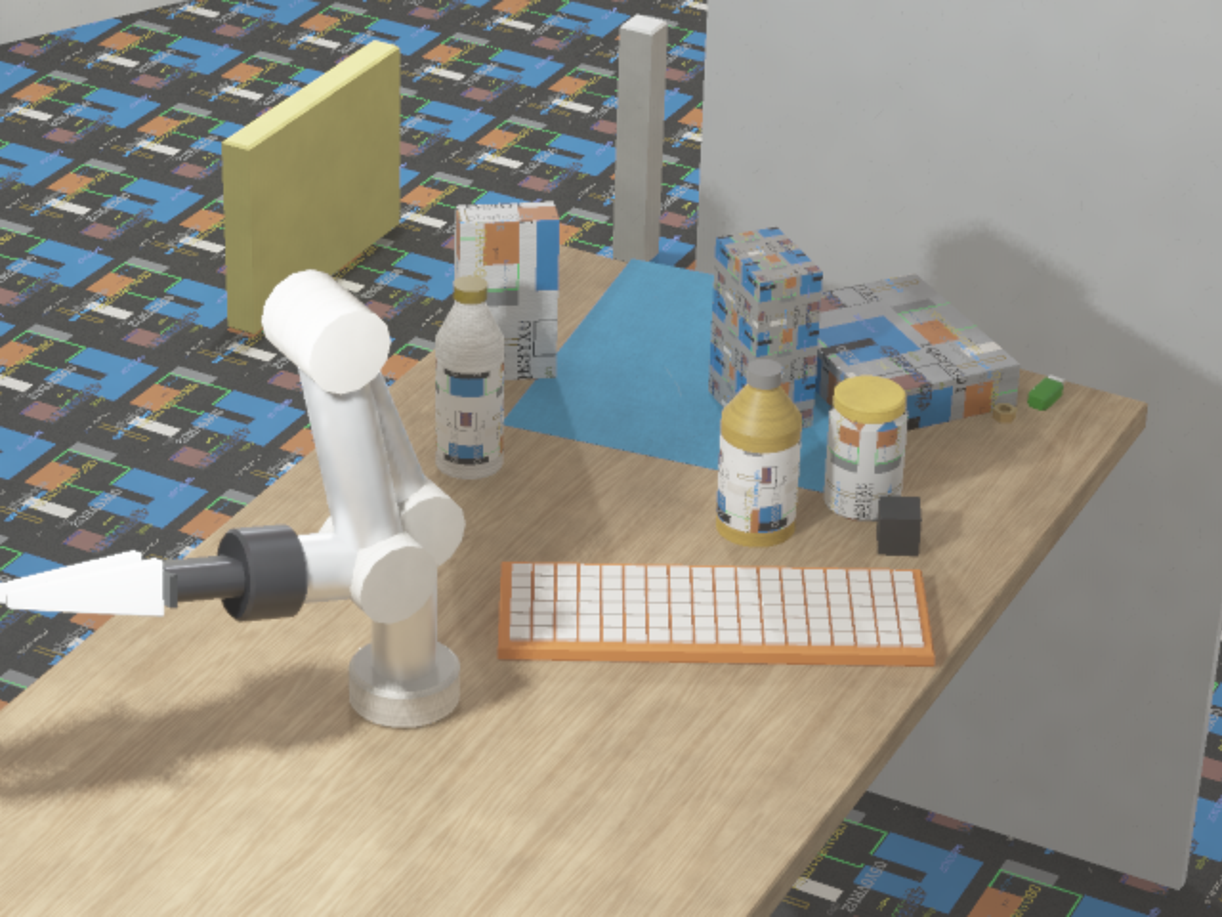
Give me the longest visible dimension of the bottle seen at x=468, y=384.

0.19 meters.

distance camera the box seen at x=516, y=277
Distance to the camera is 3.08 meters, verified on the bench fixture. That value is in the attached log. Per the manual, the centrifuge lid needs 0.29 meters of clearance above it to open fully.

3.08 meters.

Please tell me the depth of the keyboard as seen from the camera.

2.79 meters.

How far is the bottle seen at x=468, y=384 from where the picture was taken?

2.93 meters.

